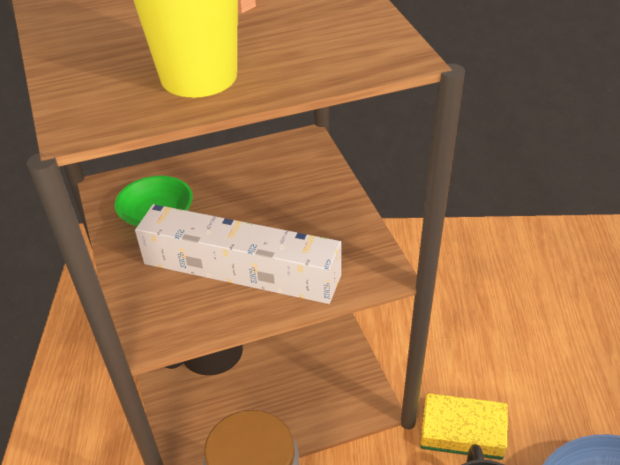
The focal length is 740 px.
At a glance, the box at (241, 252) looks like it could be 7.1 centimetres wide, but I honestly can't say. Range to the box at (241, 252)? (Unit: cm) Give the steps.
Real size ≈ 5.6 cm
Opposite edges: (232, 282), (244, 223)
Apparent size = sqrt((244 - 232)^2 + (282 - 223)^2) = 60 px
Depth = focal length * real size / apparent size = 740 * 5.6 / 60 = 69.1 cm
